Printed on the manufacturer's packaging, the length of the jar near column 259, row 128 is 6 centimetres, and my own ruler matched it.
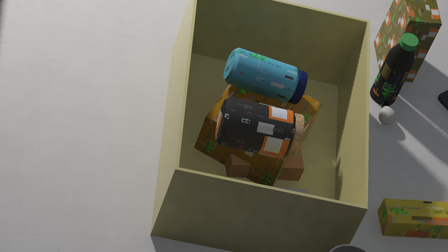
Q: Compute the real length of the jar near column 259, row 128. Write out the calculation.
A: Physical size ~ 6.0 cm (given)
There's nothing to calculate: the length is 6.0 cm.
